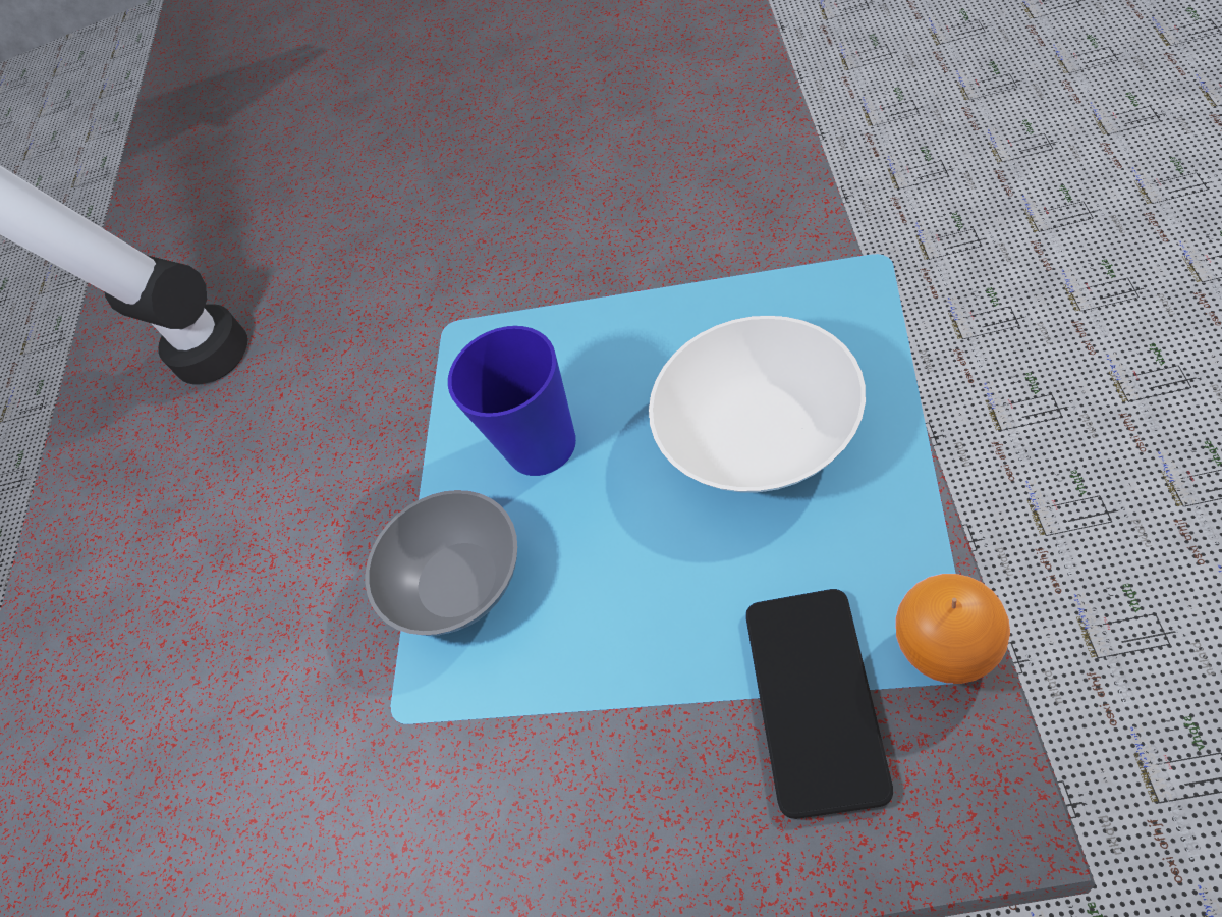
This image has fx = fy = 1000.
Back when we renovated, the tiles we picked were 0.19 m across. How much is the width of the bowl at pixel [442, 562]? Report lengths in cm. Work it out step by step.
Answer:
Distance from the camera ≈ 72.8 cm
Edge pixels: (367, 562), (515, 562)
Size in the image = 515 − 367 = 148 px
True size = distance from the camera × size in the image ÷ focal length = 72.8 × 148 ÷ 1000 = 10.8 cm
